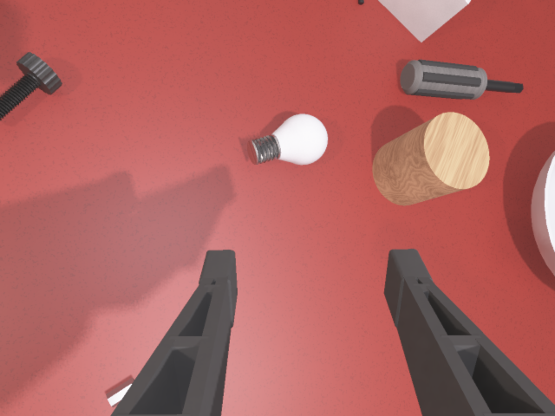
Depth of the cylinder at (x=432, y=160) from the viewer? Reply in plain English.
Approximately 27.9cm.
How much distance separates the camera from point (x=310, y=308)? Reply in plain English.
Close to 30.2cm.
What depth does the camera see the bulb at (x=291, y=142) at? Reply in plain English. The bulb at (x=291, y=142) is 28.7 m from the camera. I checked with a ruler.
I think there's been a mix-up: it looks like 28.7cm, not 28.7 m.
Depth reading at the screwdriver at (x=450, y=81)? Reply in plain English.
Looks like 34.1cm.
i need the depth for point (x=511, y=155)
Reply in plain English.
38.3cm, roughly.
